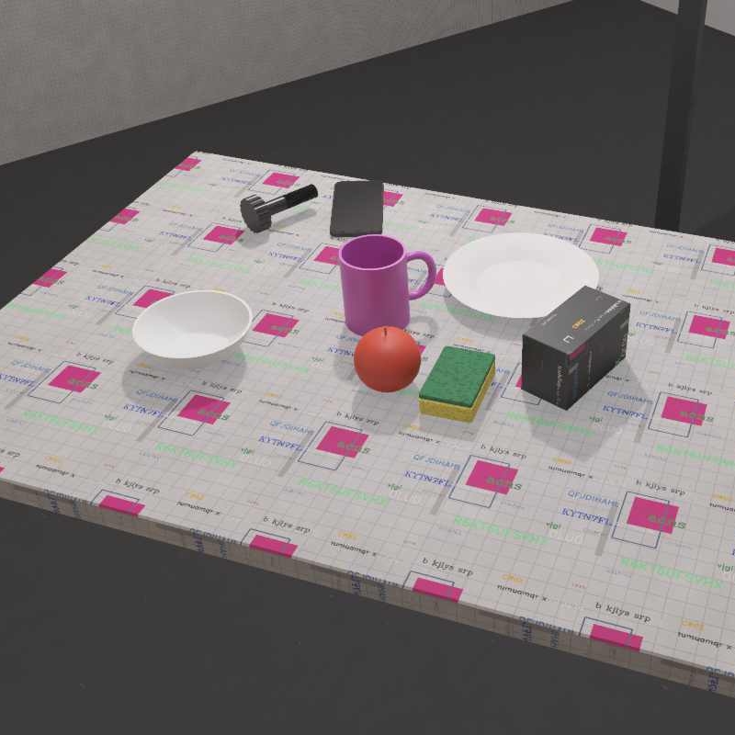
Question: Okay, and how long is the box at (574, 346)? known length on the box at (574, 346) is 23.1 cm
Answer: 23.1 cm

